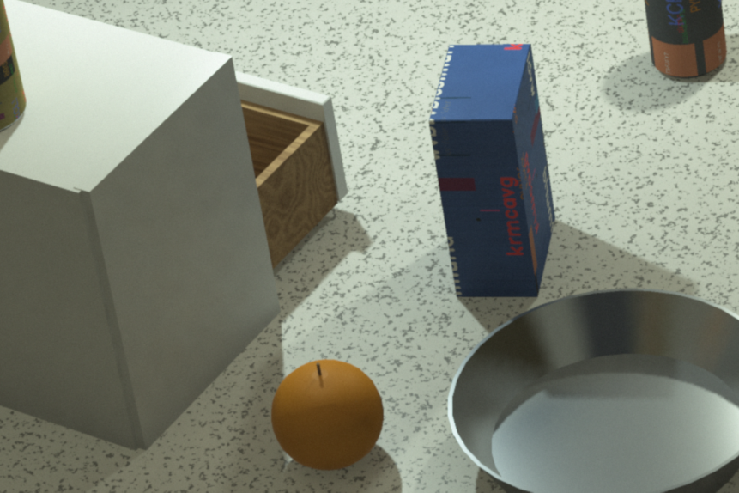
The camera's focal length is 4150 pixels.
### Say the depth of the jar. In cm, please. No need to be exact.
332 centimeters

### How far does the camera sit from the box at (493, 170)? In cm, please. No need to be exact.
311 centimeters

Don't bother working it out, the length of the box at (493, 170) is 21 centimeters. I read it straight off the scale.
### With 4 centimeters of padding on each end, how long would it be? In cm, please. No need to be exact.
29 centimeters

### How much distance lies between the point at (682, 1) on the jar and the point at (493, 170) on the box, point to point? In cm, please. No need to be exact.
33 centimeters

